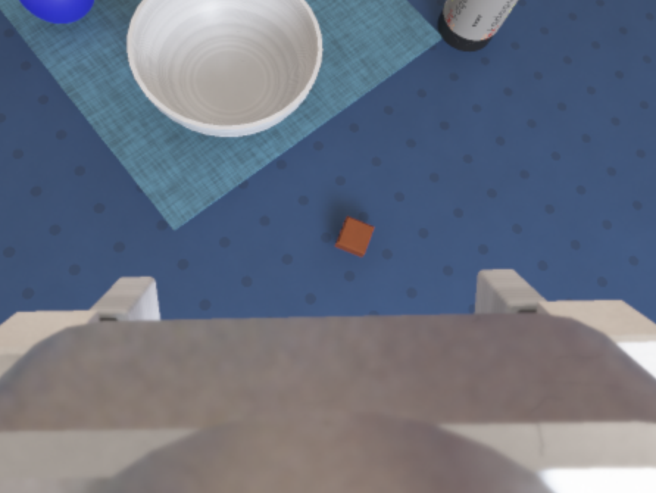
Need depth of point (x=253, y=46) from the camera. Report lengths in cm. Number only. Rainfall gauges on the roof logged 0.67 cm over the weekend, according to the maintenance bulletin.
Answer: 38.7
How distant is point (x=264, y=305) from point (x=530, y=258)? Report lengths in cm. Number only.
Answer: 20
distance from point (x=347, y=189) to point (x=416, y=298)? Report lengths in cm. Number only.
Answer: 9.4
